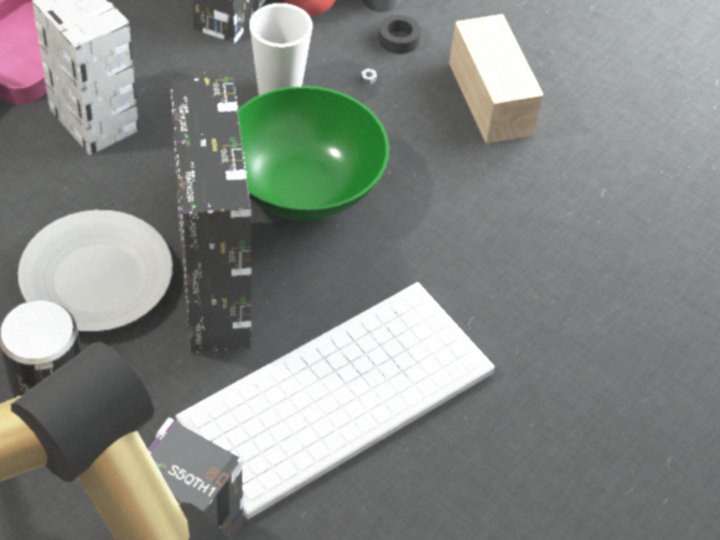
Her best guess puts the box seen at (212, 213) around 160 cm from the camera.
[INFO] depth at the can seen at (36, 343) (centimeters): 129
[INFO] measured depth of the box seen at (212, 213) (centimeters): 125
